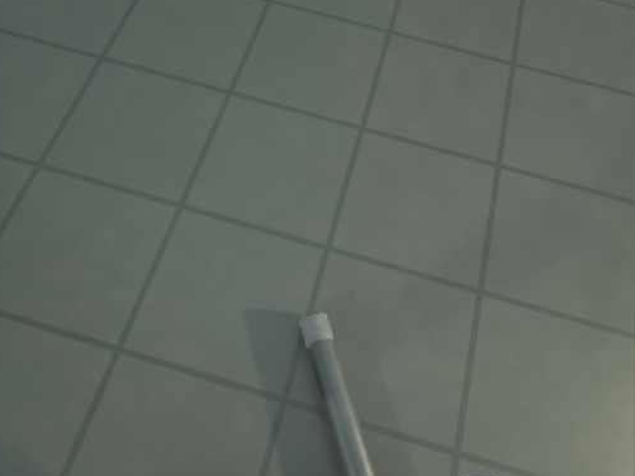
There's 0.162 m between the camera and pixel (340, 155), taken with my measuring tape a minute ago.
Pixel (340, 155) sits 0.162 m from the camera.
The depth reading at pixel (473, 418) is 0.131 m.
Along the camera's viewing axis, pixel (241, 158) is 0.157 m out.
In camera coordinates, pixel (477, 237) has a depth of 0.154 m.
